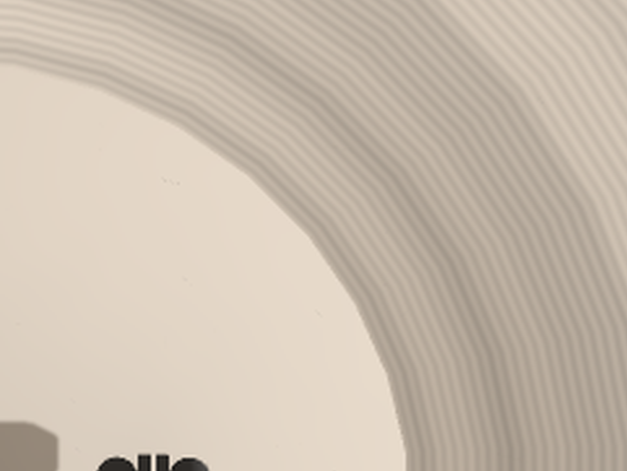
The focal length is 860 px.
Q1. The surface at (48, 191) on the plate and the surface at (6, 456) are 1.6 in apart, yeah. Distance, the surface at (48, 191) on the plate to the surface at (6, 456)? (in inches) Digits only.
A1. 1.6

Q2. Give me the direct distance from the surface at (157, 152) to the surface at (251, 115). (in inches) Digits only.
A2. 0.6

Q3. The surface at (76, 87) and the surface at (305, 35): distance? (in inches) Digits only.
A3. 1.3

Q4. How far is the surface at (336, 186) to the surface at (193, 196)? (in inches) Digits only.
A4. 0.8

